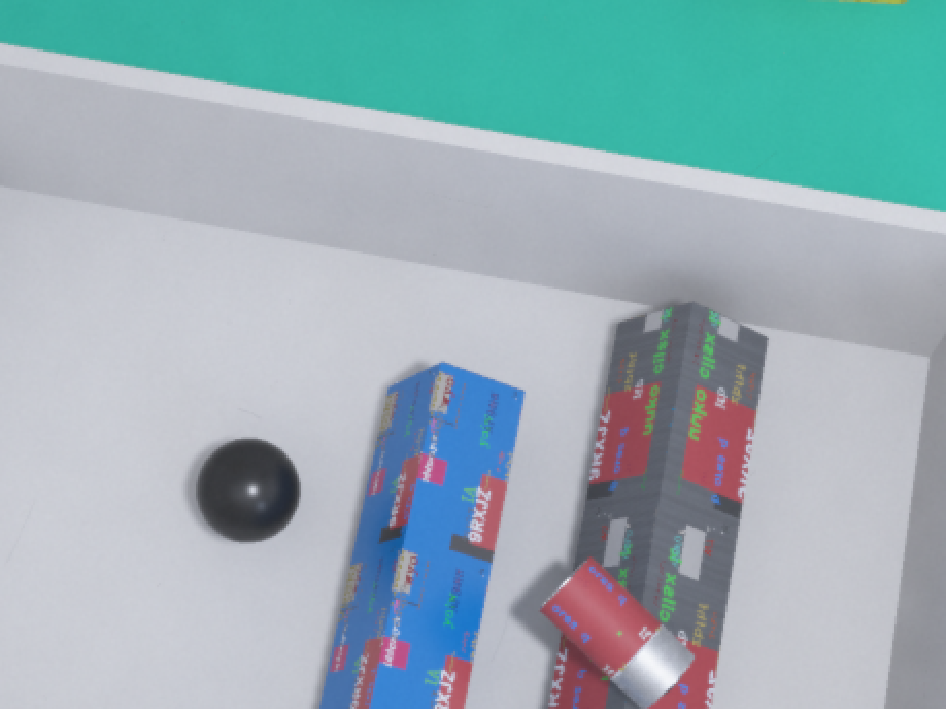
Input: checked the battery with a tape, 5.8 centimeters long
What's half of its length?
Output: 2.9 centimeters
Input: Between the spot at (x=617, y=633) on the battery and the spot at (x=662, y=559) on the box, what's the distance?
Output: around 5.5 centimeters
